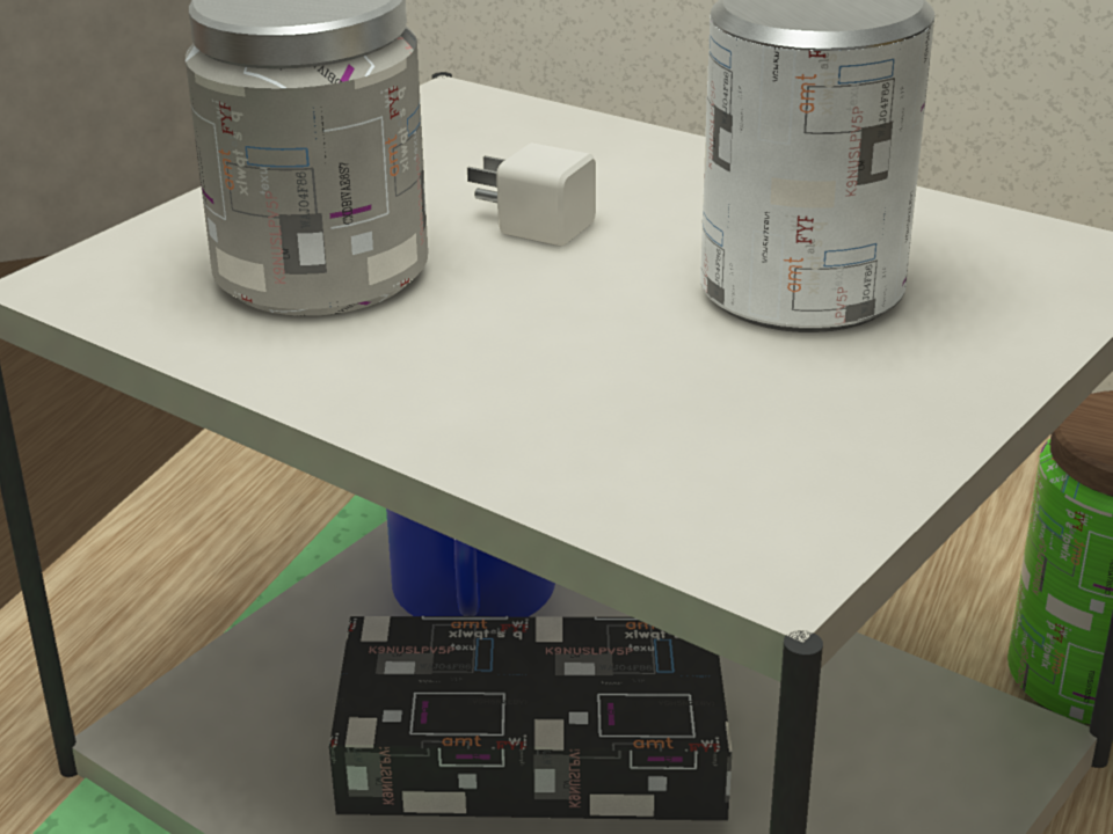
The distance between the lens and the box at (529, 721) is 73.2 cm.
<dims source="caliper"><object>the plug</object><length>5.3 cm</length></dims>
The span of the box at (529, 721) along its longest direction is 16.9 cm.
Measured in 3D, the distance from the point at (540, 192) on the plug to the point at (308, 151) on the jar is 11.2 cm.
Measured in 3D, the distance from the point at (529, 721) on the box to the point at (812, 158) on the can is 28.3 cm.
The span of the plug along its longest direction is 5.3 cm.
